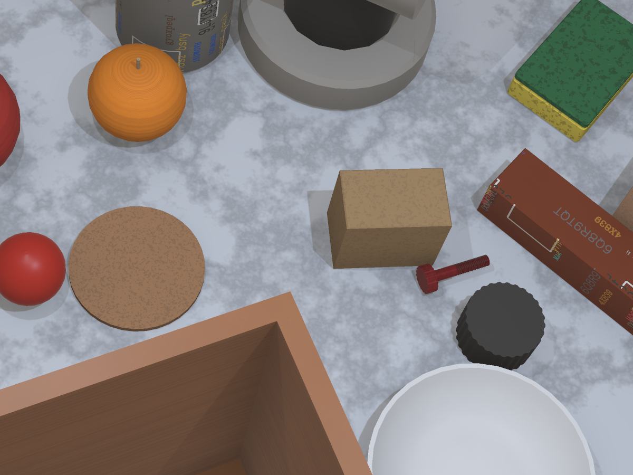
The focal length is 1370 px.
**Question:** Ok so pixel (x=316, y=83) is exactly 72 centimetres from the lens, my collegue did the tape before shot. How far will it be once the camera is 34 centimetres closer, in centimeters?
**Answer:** 38 centimetres.

